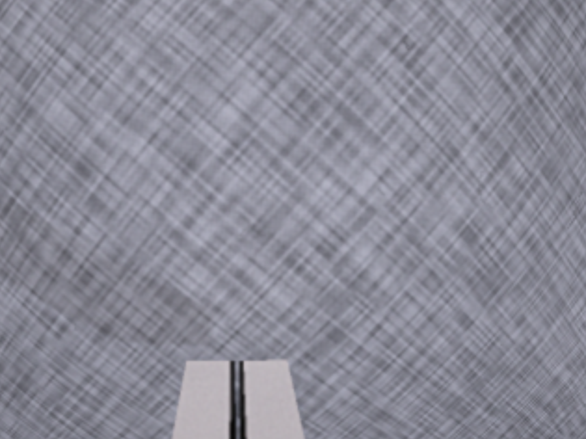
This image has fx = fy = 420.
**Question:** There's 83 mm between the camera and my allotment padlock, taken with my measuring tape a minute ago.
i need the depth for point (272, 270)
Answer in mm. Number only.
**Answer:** 93

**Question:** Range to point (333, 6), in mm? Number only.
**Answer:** 82

